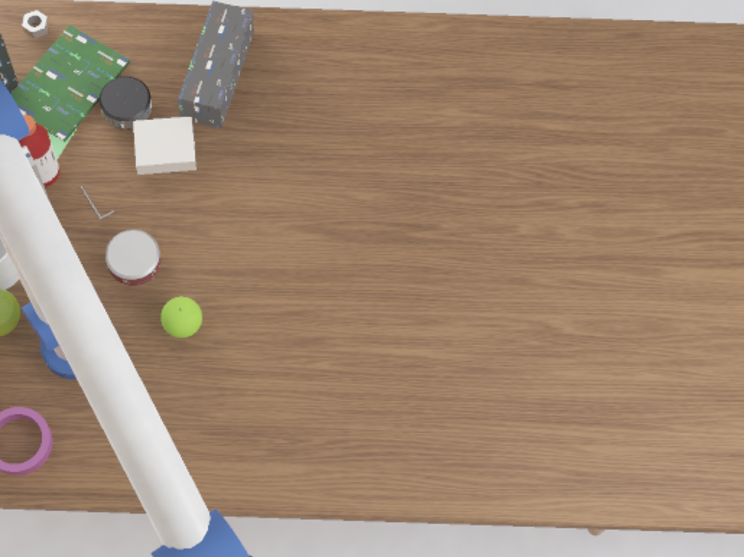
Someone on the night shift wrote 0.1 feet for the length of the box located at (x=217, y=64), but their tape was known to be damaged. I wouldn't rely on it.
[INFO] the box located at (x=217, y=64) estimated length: 0.7 feet.
